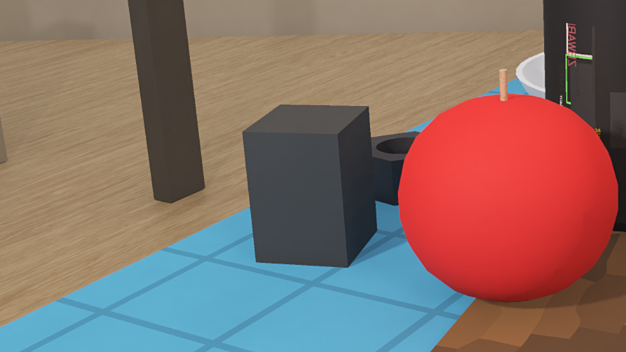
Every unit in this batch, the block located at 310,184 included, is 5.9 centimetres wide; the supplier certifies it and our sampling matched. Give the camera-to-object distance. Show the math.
Actual size: about 5.9 cm (your figure)
Endpoints: (248, 190), (374, 181)
Size in the image = sqrt((374 - 248)^2 + (190 - 181)^2) = 126 px
Focal length: about 1130 px
Distance = focal length * actual size / size in the image = 1130 * 5.9 / 126 = 52.9 cm
